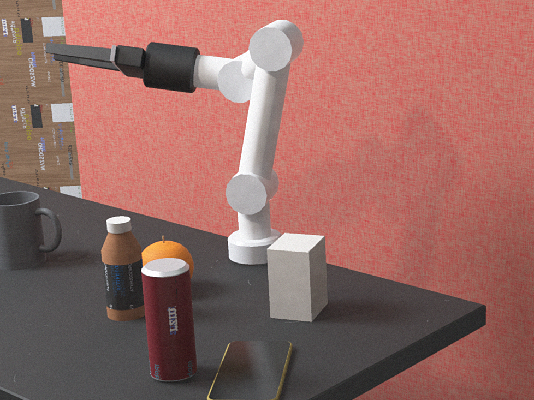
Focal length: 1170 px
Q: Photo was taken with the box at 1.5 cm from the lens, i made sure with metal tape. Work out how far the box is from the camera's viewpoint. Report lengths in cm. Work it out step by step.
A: 1.5 cm can't be right, so I'll go by the picture.
Physical span ≈ 11.1 cm
Edge pixels: (295, 234), (298, 320)
Span in the image = sqrt((298 - 295)^2 + (320 - 234)^2) = 86 px
Distance from the camera = focal length * physical span / span in the image = 1170 * 11.1 / 86 = 151.0 cm
